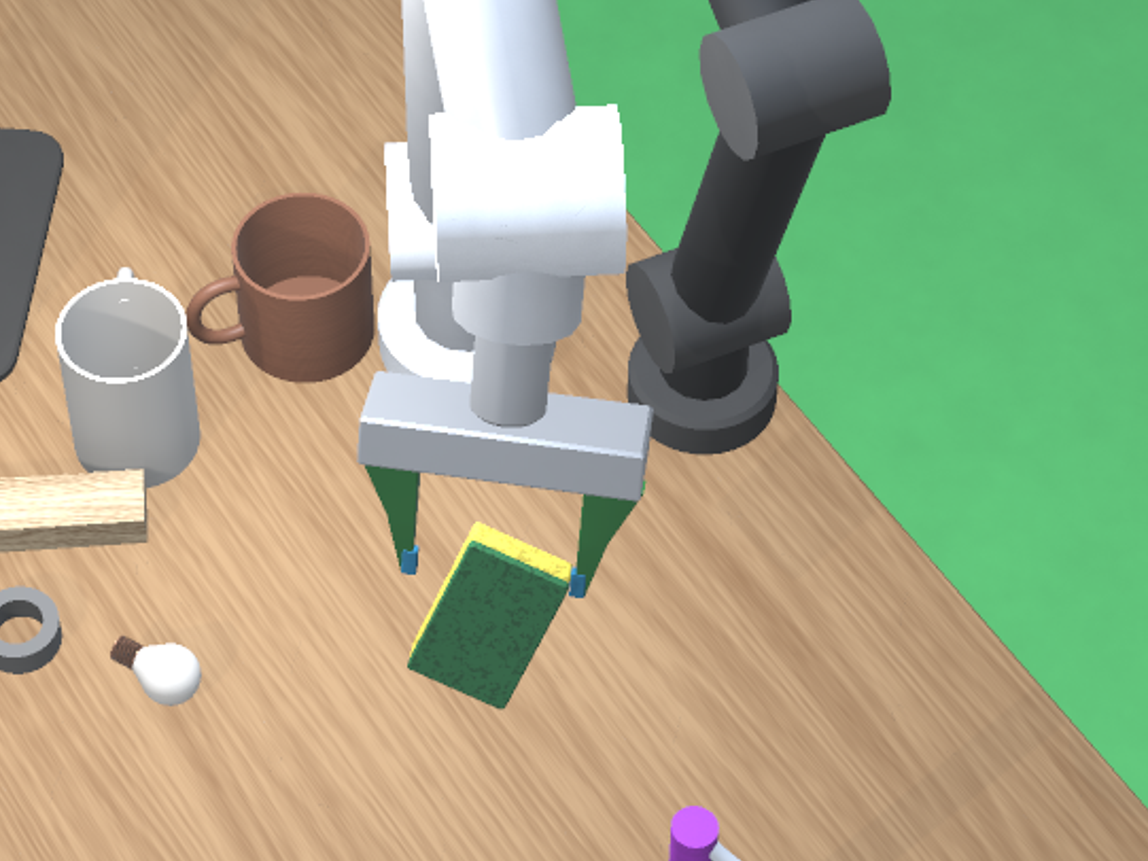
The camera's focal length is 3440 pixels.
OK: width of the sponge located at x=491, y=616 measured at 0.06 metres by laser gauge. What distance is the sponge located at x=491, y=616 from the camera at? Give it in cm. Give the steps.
Actual size = 6.0 cm (given)
Edges: (440, 590), (540, 641)
Apparent size = √((540 - 440)² + (641 - 590)²) = 112 px
Depth = focal length × actual size / apparent size = 3440 × 6.0 / 112 = 184.3 cm
